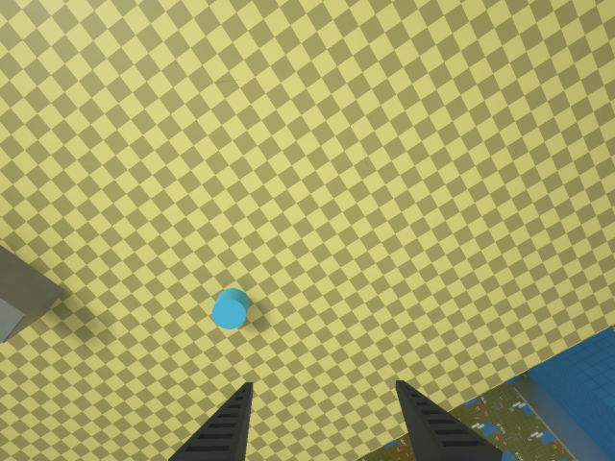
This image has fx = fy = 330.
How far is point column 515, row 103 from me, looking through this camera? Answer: roughly 12 inches
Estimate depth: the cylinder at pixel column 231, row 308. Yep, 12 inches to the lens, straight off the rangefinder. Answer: 12 inches
